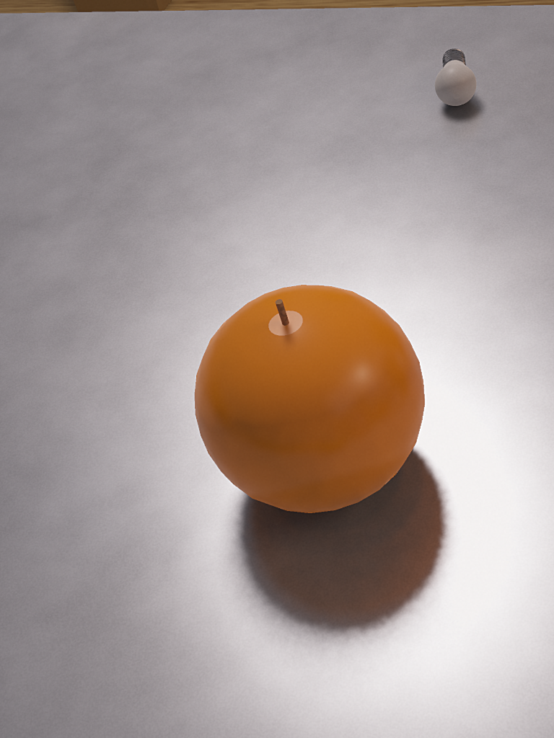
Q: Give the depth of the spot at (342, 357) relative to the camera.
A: 39.8 cm
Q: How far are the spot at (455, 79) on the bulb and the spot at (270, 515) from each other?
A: 26.1 cm
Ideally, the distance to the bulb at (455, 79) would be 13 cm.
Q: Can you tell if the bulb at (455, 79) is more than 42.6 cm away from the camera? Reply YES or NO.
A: YES
